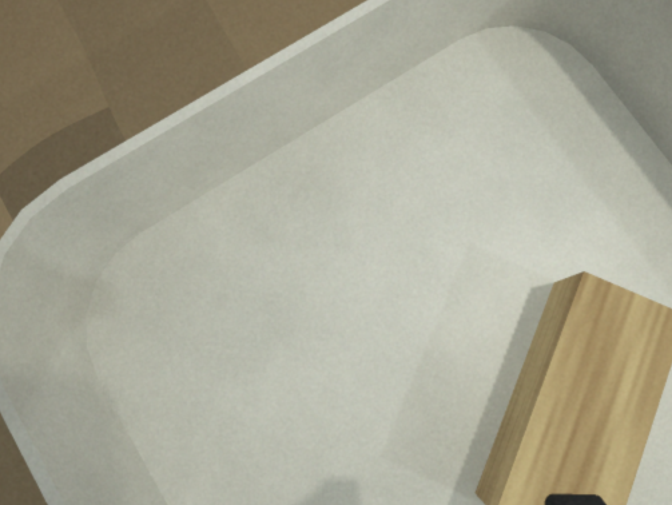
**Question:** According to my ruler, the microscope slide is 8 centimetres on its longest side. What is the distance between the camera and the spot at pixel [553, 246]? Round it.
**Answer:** approximately 18 centimetres

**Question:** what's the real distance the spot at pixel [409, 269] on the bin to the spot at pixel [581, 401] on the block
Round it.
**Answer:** approximately 6 centimetres

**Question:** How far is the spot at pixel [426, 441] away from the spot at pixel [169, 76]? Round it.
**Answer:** approximately 15 centimetres

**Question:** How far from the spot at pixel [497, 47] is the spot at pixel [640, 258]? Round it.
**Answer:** approximately 8 centimetres

